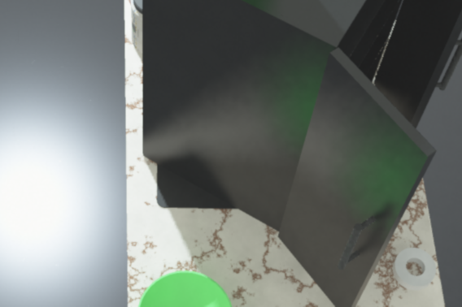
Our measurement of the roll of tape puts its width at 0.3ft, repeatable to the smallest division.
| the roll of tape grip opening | 0.3ft. |
